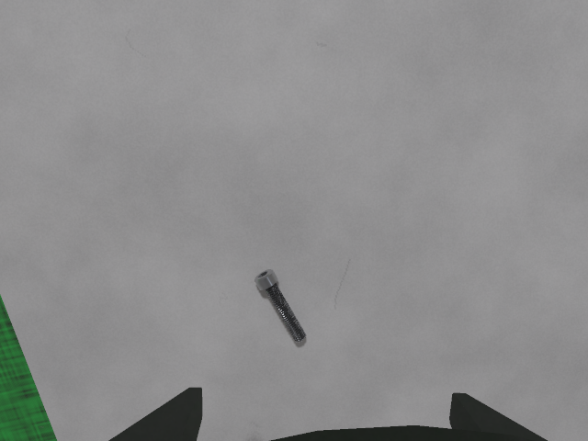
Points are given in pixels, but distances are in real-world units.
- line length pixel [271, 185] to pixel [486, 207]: 9.4 cm
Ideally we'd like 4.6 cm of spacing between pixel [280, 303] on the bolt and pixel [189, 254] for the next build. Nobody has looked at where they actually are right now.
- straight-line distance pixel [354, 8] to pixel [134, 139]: 10.2 cm
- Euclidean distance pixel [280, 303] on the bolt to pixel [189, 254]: 4.5 cm
